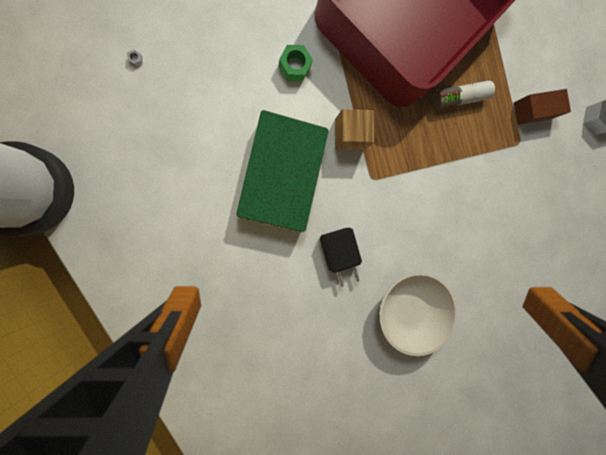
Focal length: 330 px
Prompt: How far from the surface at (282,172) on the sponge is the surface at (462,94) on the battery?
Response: About 22.9 cm

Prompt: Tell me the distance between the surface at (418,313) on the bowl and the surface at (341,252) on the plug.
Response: About 12.4 cm

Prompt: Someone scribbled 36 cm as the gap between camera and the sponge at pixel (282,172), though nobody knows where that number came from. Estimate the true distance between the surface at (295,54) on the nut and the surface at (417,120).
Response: About 16.1 cm

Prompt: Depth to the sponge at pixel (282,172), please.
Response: About 34.5 cm

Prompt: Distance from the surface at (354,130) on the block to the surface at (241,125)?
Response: About 12.3 cm

